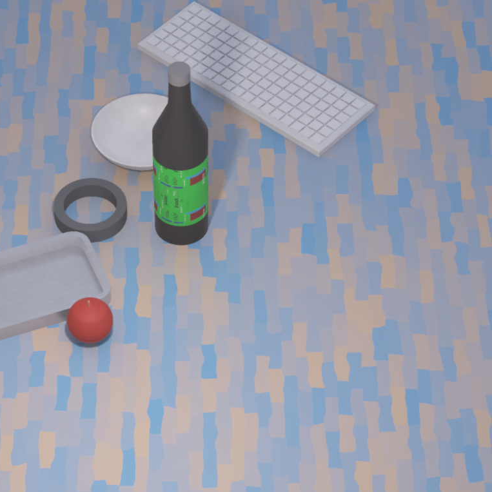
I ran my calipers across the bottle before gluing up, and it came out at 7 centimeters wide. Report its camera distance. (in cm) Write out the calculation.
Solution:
Actual span = 7.0 cm (given)
Edges: (153, 153), (207, 153)
Apparent span = 207 - 153 = 54 px
Focal length ≈ 2060 px
Depth = focal length · actual span / apparent span = 2060 · 7.0 / 54 = 267.0 cm
